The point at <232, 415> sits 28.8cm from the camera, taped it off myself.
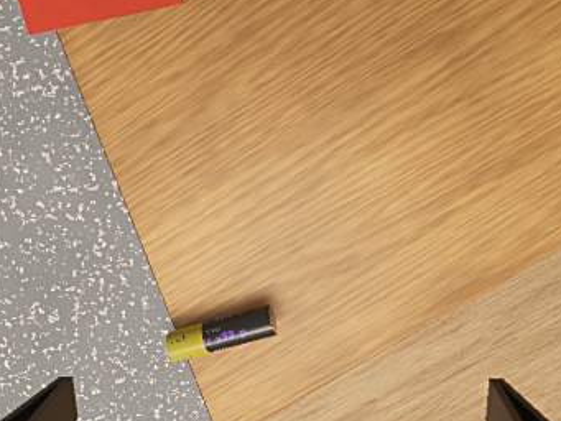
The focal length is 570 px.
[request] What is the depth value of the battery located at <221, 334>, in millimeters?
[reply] 258
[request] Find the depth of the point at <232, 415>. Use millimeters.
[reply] 288
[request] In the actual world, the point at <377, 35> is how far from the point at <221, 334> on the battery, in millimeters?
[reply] 147
